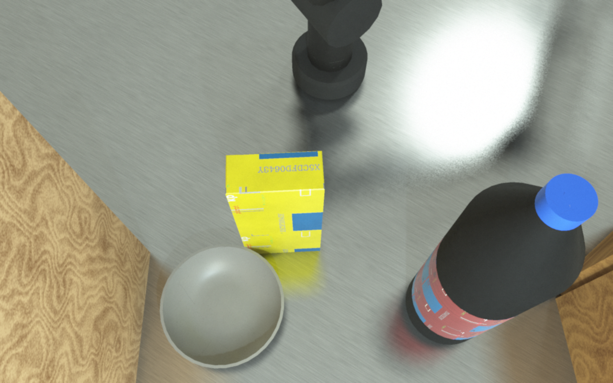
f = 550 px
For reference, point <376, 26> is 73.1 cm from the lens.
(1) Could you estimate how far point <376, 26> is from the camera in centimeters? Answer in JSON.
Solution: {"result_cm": 73.1}
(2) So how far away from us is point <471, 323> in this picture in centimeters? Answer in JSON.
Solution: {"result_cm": 45.8}
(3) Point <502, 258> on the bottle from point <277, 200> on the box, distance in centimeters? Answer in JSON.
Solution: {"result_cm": 19.3}
